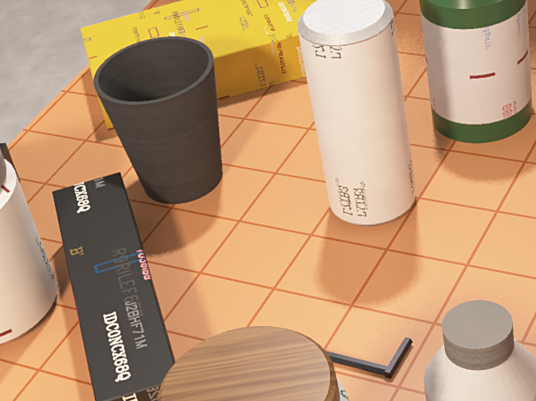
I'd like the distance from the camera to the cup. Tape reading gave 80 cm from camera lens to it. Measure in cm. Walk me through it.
Distance from the camera = 80.0 cm (given)
Answer: 80.0 cm
